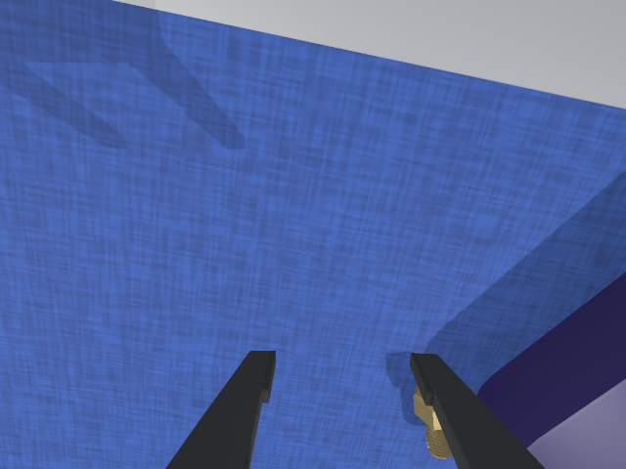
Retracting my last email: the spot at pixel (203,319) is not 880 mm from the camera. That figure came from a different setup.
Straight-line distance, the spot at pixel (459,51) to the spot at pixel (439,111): 27 mm.
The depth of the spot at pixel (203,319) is 185 mm.
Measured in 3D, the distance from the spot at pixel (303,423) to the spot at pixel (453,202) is 173 mm.
